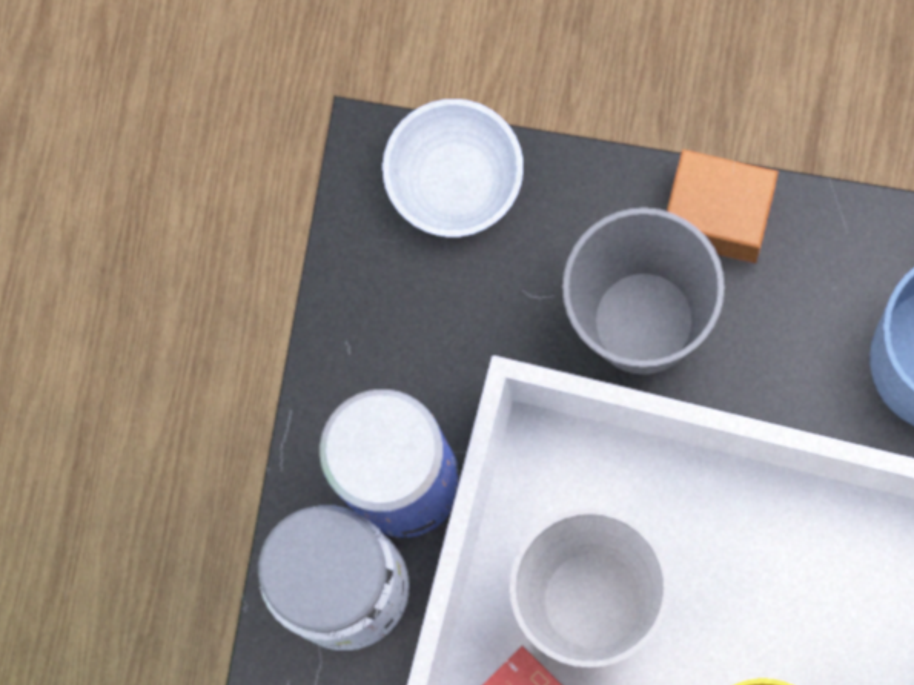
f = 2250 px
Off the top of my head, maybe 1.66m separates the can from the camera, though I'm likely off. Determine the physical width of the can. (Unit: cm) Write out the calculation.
Depth ≈ 120.7 cm
Opposite edges: (349, 504), (434, 420)
Size in pixels = √((434 - 349)² + (504 - 420)²) = 120 px
Actual size = depth × size in pixels / focal length = 120.7 × 120 / 2250 = 6.4 cm
